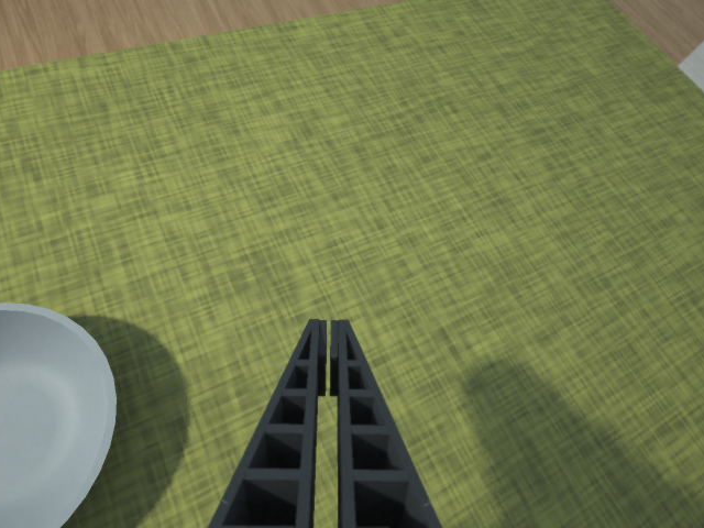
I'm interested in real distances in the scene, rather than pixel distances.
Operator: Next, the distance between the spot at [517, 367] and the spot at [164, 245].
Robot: 184 millimetres
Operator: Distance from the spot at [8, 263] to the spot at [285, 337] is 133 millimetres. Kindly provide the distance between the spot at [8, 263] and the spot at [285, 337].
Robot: 133 millimetres
